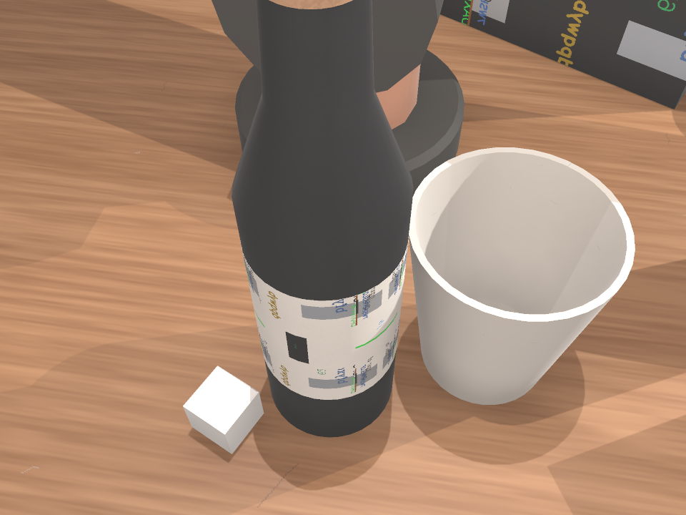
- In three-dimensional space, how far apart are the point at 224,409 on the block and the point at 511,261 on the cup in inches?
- It's about 6 inches.
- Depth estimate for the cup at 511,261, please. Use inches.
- The cup at 511,261 sits about 13.4 inches away.
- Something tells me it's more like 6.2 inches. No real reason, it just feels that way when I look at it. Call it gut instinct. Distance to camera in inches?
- Estimated at 13.4 inches.
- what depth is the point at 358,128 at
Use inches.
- The depth is 7.6 inches.
